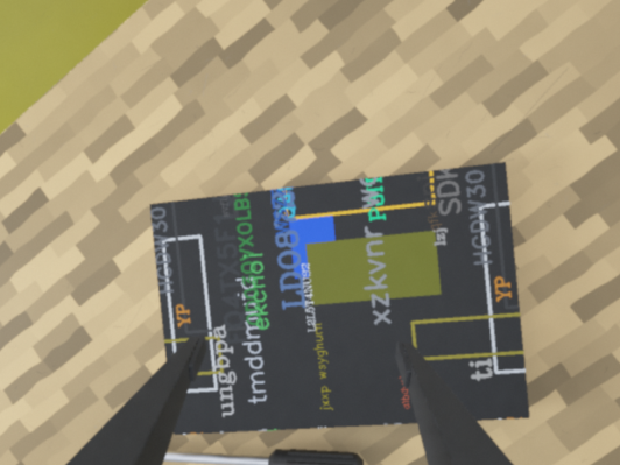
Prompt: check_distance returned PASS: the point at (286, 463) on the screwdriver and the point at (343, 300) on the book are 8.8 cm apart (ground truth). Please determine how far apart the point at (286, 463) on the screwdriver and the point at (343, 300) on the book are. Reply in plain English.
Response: The segment joining the point at (286, 463) on the screwdriver and the point at (343, 300) on the book has a length of 8.8 cm.

